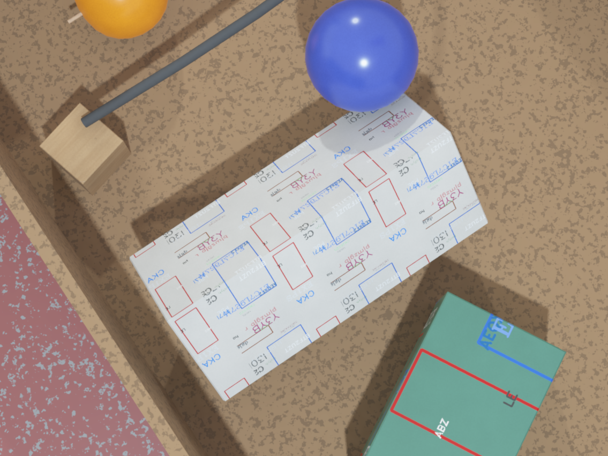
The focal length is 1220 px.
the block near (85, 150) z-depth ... 30 in
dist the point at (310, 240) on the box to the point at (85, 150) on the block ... 6 in
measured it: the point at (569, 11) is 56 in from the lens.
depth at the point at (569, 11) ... 56 in
